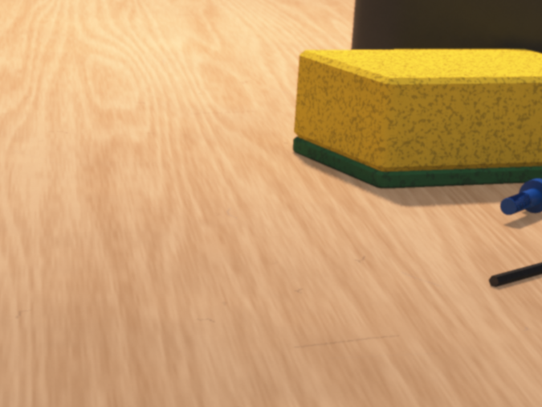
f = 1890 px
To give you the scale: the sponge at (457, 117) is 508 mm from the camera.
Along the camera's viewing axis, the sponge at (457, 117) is 508 mm out.
